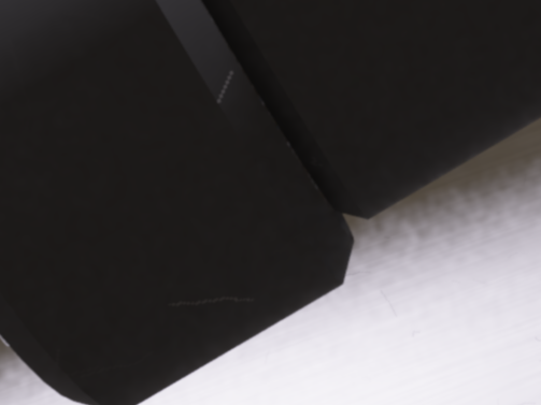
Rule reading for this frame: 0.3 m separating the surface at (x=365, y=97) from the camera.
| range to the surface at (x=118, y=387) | 0.31 m |
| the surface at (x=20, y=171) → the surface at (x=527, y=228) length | 0.55 m |
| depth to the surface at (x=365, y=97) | 0.3 m |
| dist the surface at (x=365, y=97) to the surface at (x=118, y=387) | 0.06 m |
